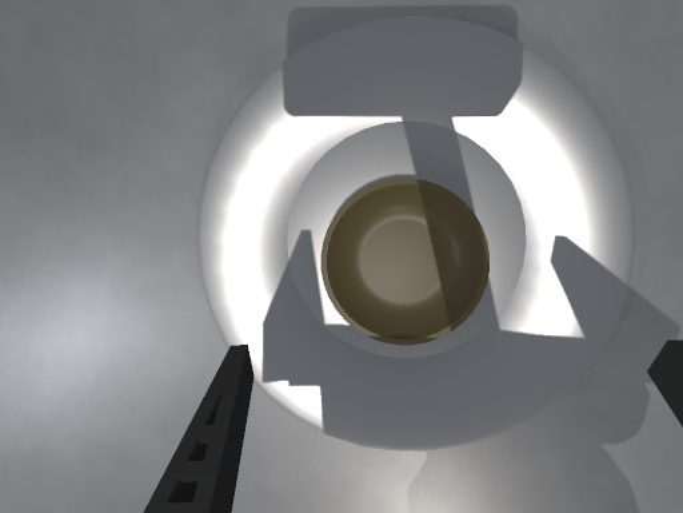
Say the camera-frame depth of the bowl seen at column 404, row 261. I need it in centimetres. 22.5
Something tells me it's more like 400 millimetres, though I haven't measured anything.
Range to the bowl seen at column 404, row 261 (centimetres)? 22.5
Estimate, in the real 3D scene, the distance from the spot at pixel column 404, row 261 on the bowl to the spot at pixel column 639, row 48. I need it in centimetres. 15.6
